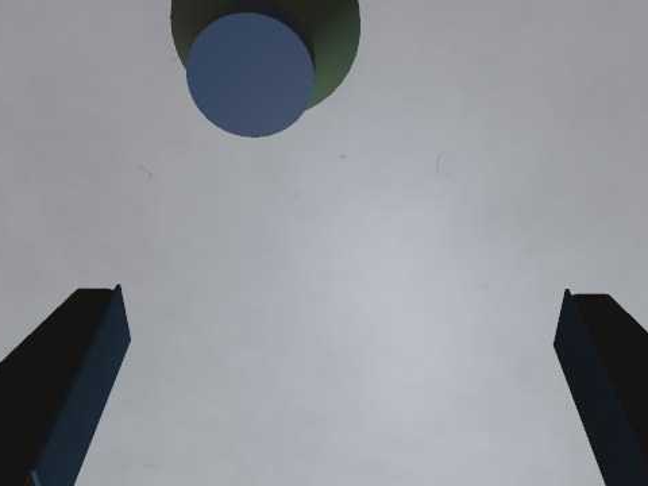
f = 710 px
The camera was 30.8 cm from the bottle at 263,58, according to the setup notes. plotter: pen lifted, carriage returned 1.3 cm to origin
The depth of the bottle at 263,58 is 30.8 cm.
